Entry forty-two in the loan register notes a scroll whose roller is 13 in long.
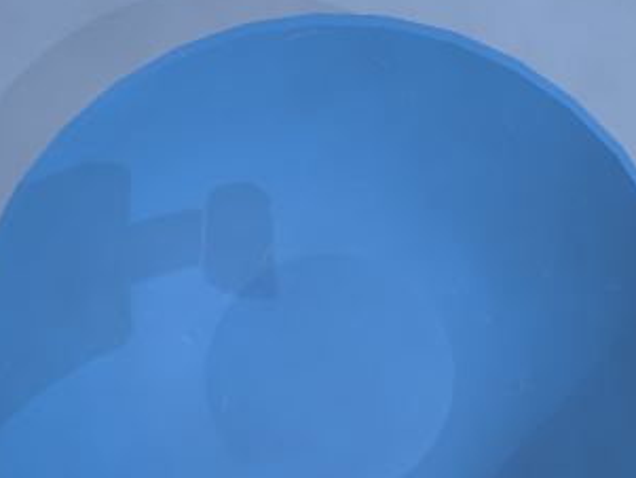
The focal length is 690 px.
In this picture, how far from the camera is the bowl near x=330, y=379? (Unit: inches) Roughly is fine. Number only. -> 9
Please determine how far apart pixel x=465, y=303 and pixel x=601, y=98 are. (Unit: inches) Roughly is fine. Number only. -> 4
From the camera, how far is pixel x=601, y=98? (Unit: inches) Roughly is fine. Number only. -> 9
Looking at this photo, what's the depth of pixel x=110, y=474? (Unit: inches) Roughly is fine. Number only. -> 8
